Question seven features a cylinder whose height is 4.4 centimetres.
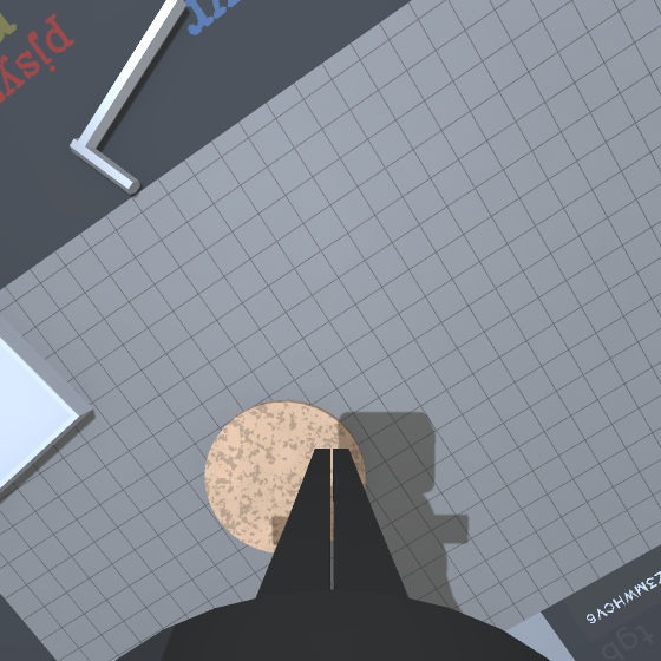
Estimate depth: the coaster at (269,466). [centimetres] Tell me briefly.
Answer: Close to 20.3 centimetres.
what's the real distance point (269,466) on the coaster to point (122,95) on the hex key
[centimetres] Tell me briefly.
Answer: Estimated: 20 centimetres.
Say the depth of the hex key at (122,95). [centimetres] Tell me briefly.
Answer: 17.8 centimetres, roughly.
